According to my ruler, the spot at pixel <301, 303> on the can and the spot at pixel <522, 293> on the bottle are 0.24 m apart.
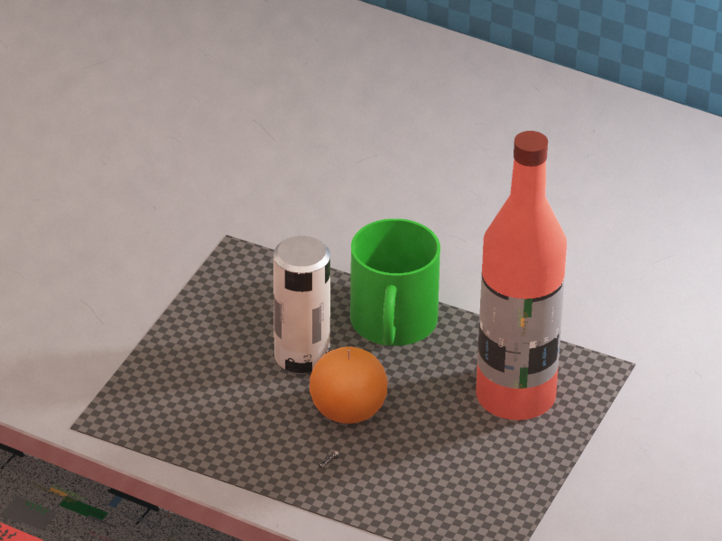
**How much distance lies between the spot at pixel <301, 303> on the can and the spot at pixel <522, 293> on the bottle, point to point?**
0.24 m

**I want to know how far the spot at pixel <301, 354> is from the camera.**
3.11 m

